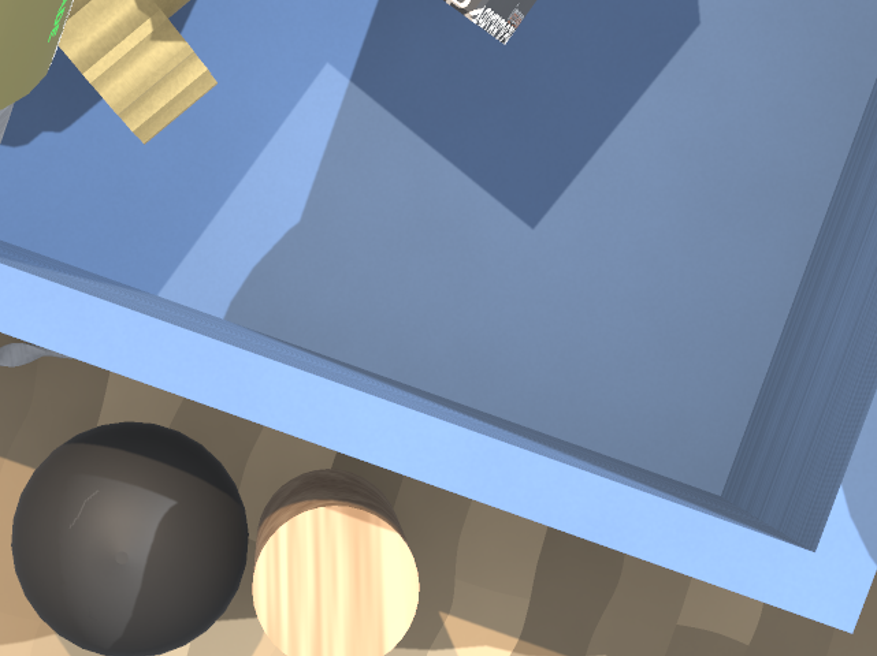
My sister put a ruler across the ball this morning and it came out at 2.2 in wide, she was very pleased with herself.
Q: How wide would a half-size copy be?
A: That would be 1.1 in.
